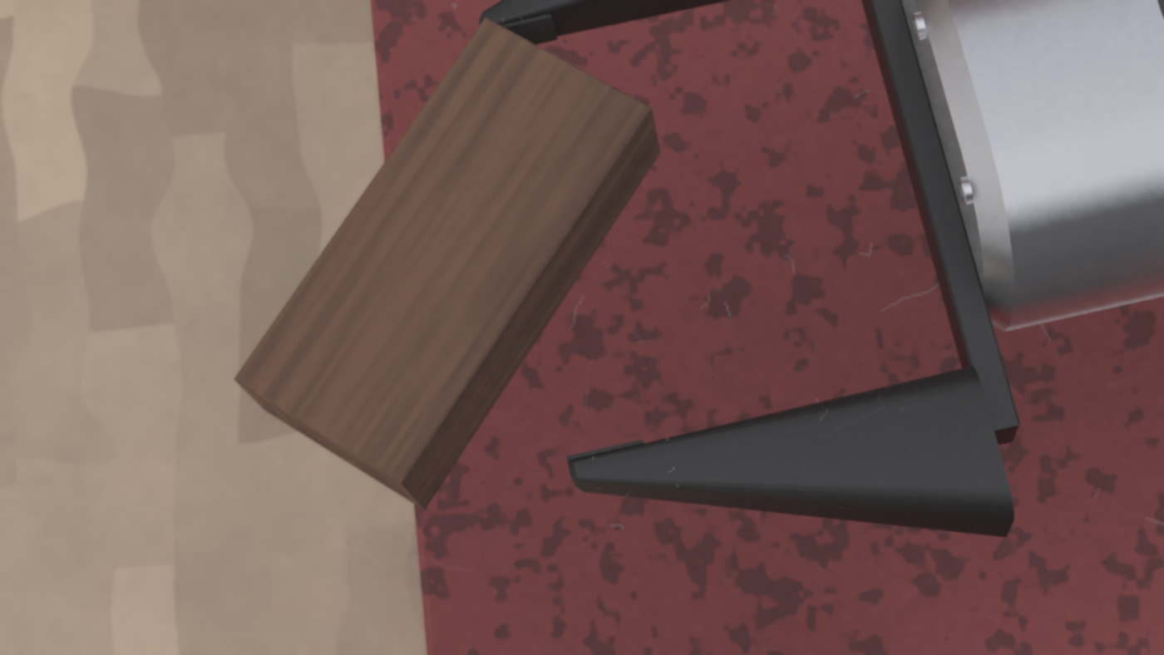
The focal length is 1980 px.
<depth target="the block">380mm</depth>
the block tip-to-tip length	89mm
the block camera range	380mm
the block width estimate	45mm
